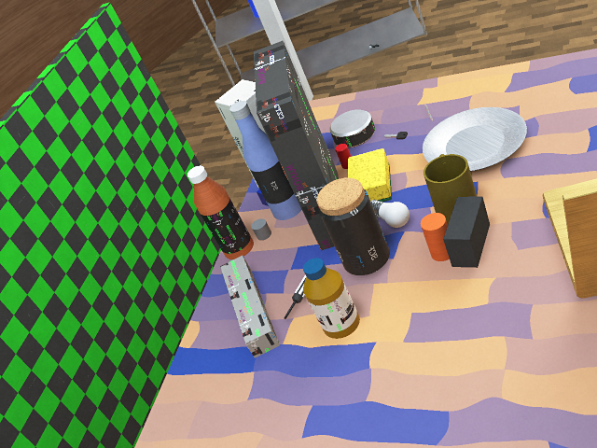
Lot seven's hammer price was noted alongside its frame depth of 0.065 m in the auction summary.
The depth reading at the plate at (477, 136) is 1.277 m.
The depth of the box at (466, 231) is 1.029 m.
